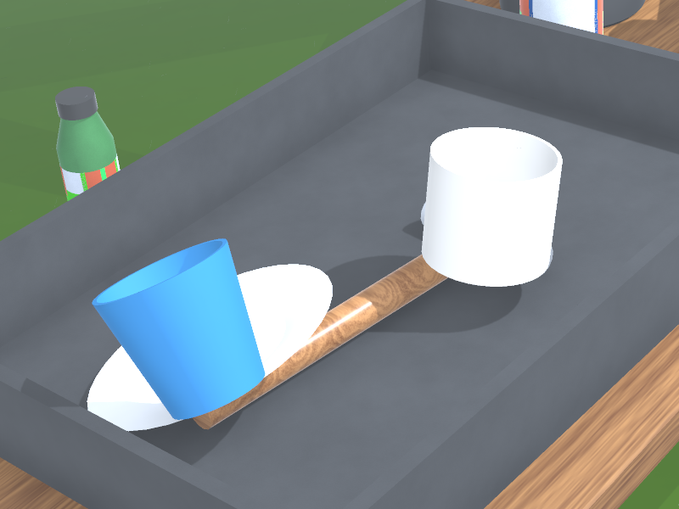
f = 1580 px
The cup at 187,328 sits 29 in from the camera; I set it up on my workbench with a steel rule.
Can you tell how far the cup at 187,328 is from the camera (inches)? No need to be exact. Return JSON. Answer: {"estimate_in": 29}
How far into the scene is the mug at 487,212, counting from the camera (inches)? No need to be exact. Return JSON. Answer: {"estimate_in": 33}
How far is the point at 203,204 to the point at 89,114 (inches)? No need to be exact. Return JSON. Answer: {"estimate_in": 4}
